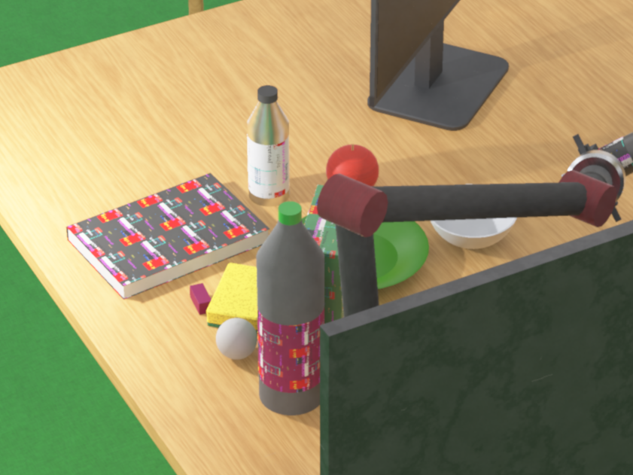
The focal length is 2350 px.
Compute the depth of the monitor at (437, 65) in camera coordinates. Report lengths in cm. 375 cm
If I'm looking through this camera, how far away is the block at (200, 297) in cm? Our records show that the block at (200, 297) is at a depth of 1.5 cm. That 1.5 cm doesn't fit this picture. I'd estimate 330 cm.
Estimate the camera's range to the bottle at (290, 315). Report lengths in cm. 303 cm
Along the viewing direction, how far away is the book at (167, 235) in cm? 341 cm
